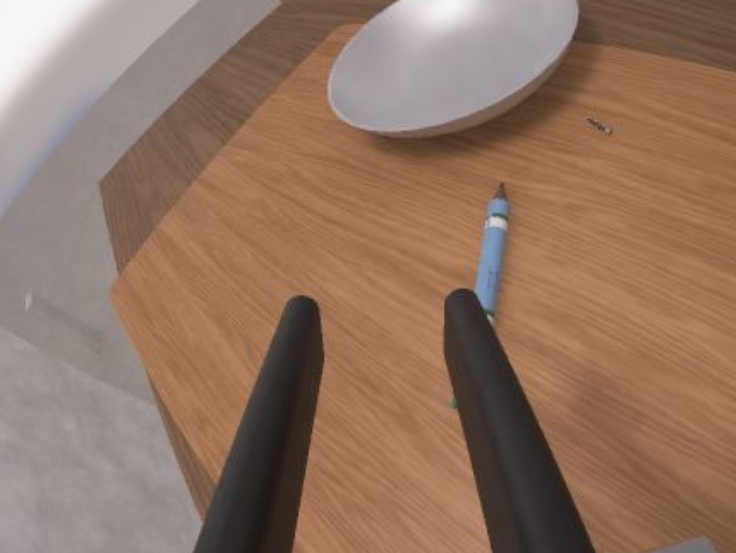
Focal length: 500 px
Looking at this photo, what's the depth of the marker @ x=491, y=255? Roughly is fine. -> 9 inches
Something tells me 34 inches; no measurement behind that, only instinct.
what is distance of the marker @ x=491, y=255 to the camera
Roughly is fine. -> 9 inches
